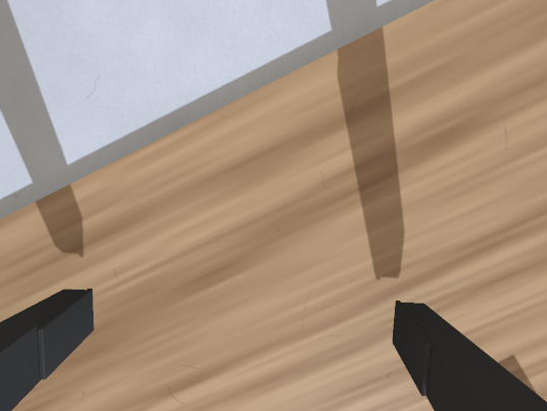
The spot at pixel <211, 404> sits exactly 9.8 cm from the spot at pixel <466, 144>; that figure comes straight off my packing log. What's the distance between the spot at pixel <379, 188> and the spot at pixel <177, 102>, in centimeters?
I get 5.6 cm.
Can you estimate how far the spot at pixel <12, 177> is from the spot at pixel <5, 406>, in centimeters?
It comes to 6.1 cm.
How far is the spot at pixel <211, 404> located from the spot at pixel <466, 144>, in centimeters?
It comes to 9.8 cm.
